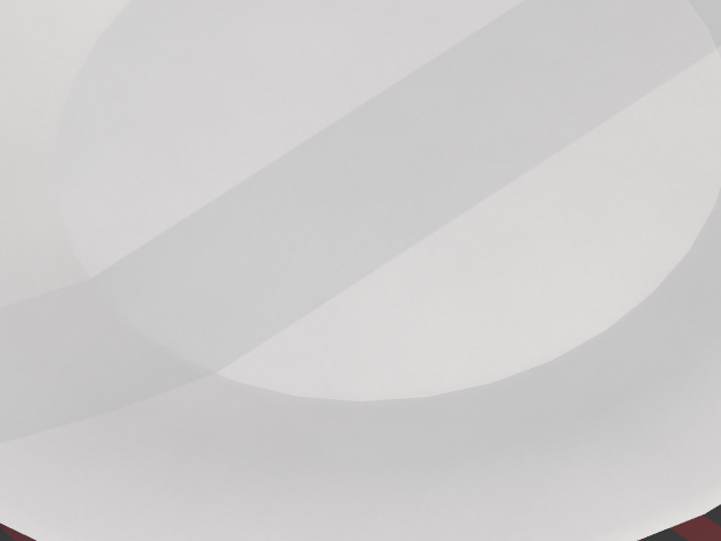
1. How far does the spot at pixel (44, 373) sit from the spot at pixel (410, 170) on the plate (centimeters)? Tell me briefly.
Roughly 7 cm in a straight line.
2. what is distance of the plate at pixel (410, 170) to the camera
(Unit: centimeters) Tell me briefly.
32 cm from the camera.
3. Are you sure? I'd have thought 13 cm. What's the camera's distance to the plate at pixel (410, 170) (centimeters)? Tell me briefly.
The depth is 32 cm.
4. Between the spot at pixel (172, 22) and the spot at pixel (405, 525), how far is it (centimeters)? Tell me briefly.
~12 cm
